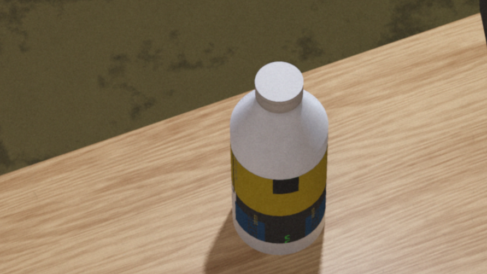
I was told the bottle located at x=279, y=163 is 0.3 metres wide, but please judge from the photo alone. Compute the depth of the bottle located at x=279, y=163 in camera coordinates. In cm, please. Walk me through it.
Real span: about 6.1 cm
Opposite edges: (230, 158), (327, 158)
Apparent span = 327 - 230 = 97 px
Focal length: about 2220 px
Distance = focal length * real span / apparent span = 2220 * 6.1 / 97 = 139.6 cm
